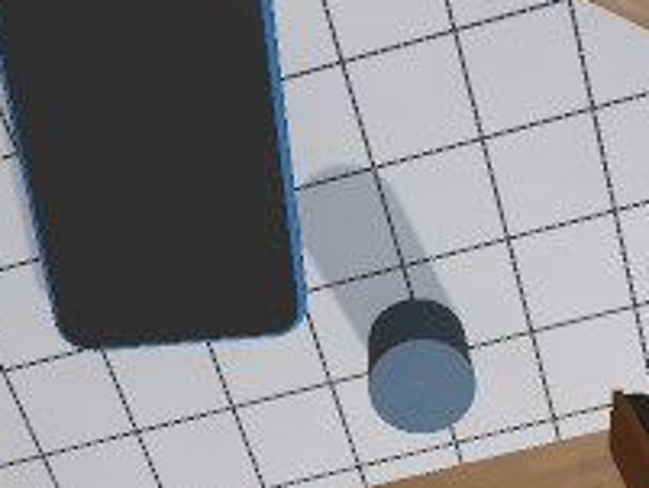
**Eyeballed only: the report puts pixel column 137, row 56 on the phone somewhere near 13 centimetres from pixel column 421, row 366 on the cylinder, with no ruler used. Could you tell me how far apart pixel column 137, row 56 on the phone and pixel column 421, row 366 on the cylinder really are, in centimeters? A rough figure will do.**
12 centimetres

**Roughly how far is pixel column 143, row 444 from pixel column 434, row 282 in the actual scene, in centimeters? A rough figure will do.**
11 centimetres

